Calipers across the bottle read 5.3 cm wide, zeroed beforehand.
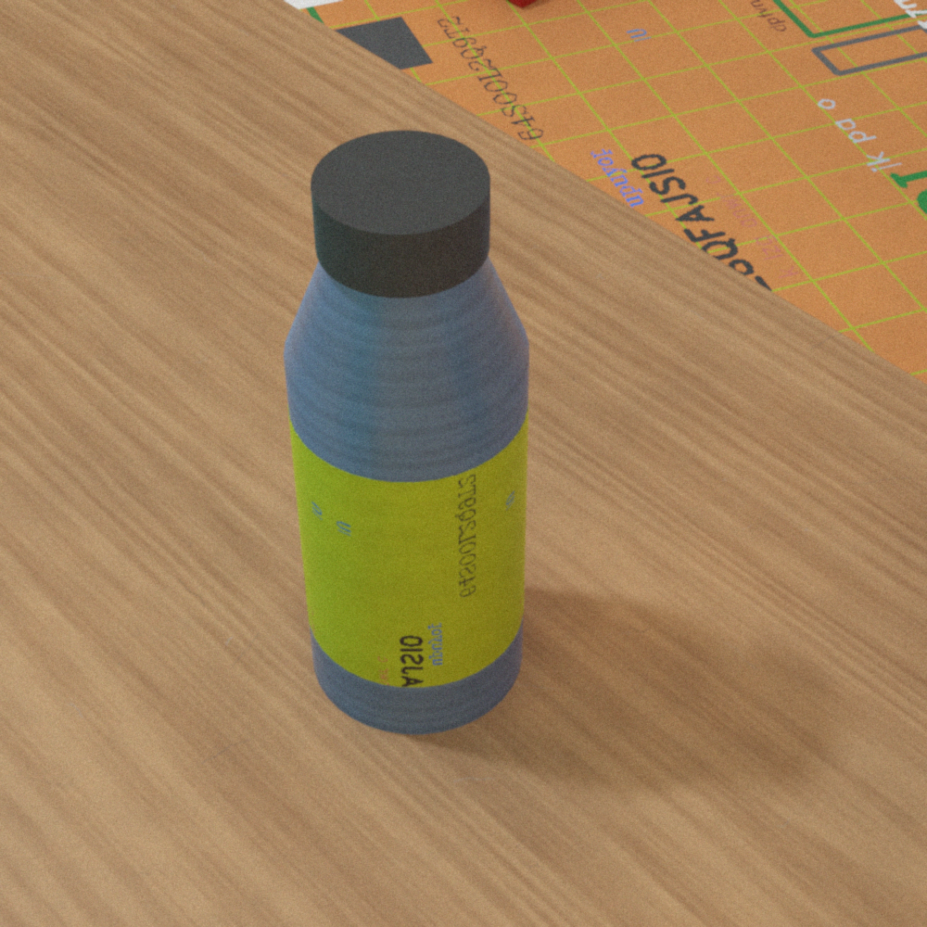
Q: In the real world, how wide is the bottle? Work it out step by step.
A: True span ≈ 5.3 cm (from the question)
No estimate is needed, so the answer is 5.3 cm.
